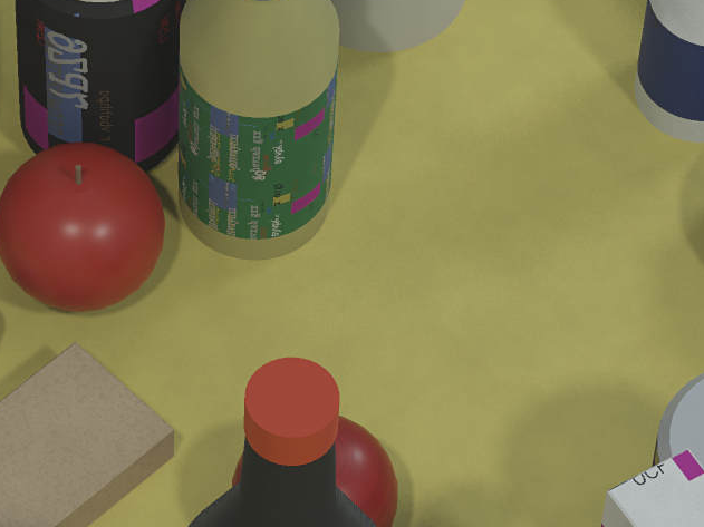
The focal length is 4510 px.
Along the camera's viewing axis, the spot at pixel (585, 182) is 6 feet out.
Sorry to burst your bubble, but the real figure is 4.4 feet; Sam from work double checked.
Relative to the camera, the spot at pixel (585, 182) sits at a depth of 4.4 feet.
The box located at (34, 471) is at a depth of 4.1 feet.
